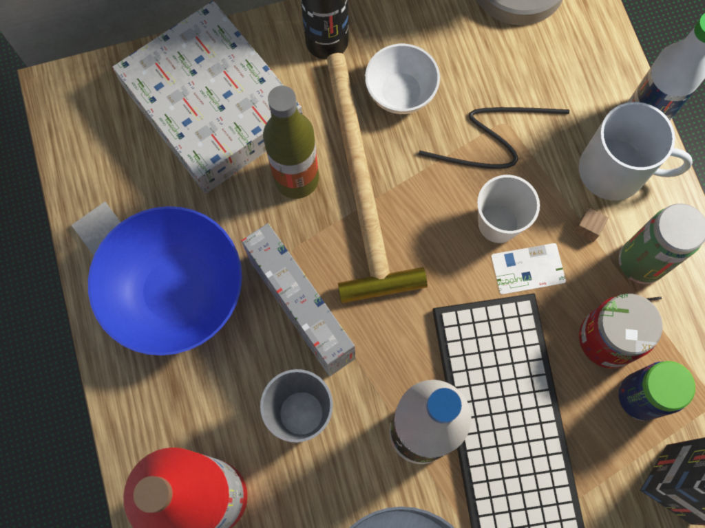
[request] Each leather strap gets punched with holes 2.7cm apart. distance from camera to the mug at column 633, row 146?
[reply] 114.4cm
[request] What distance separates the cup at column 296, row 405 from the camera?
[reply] 105.5cm
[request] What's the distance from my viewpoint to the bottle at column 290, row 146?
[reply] 98.3cm
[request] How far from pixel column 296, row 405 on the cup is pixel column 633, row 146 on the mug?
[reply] 55.9cm
